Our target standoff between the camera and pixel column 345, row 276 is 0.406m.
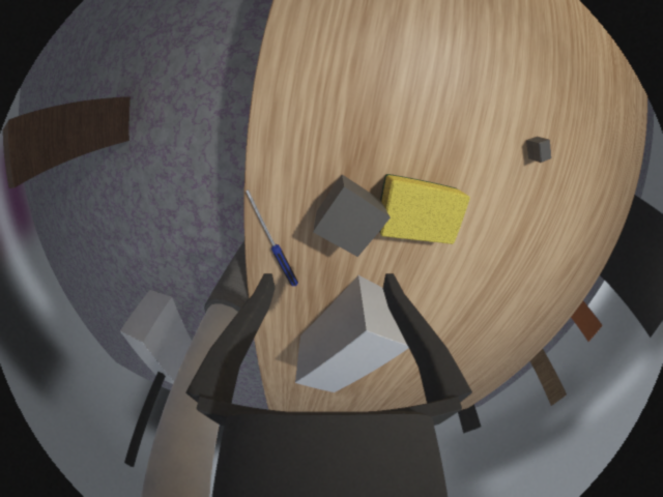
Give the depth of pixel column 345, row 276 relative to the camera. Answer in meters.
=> approx. 0.308m
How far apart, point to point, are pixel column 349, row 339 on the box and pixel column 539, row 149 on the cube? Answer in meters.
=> approx. 0.351m
